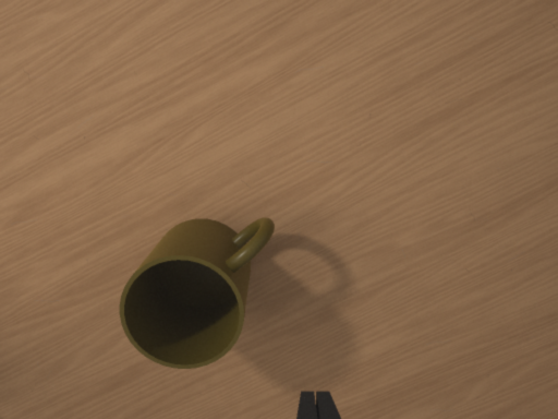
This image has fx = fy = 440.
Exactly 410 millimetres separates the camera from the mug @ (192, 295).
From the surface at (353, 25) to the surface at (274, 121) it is 101 millimetres.
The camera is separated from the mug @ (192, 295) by 410 millimetres.
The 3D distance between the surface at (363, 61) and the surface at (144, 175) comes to 211 millimetres.
